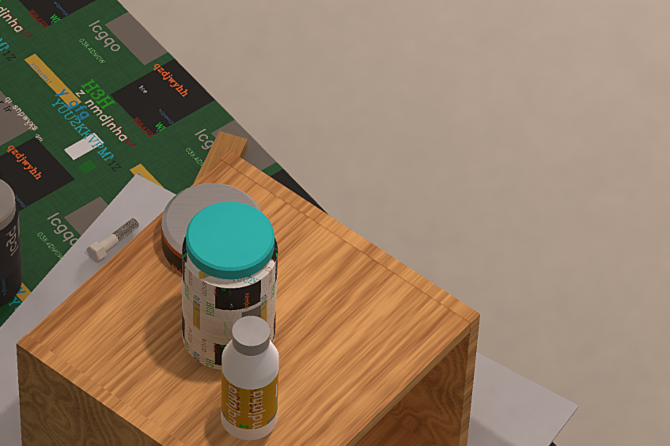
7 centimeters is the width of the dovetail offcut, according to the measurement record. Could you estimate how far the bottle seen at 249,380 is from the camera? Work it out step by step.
Real size ≈ 4.5 cm
Edges: (221, 377), (277, 378)
Size in the image = √((277 − 221)² + (378 − 377)²) = 56 px
Focal length ≈ 3900 px
Depth = focal length × real size / size in the image = 3900 × 4.5 / 56 = 313.4 cm
